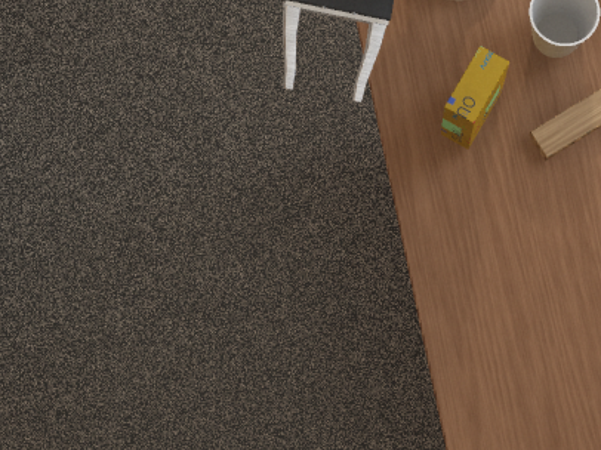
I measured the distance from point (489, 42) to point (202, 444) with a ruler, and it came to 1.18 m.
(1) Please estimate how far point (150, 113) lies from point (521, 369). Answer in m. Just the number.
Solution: 1.26
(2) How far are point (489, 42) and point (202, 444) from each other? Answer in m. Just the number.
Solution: 1.18
